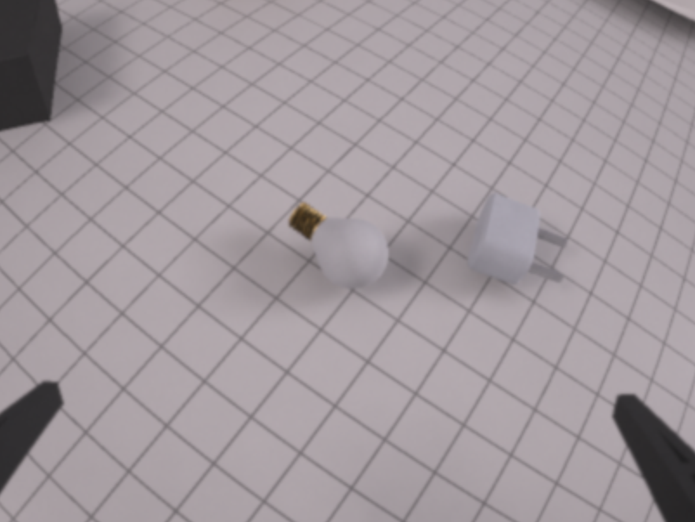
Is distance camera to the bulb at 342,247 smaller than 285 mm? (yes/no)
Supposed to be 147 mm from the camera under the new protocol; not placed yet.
yes
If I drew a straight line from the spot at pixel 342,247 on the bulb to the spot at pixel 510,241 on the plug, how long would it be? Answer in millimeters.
about 68 mm
